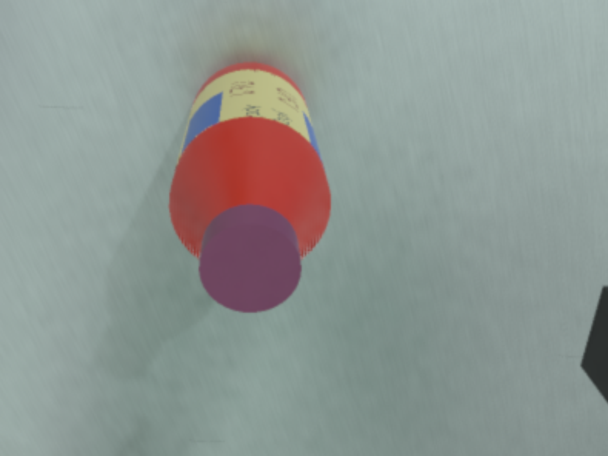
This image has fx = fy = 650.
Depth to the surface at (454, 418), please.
Approx. 0.412 m.
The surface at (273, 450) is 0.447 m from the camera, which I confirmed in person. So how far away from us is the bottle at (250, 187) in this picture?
Approx. 0.218 m.
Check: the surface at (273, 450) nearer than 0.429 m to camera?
No.
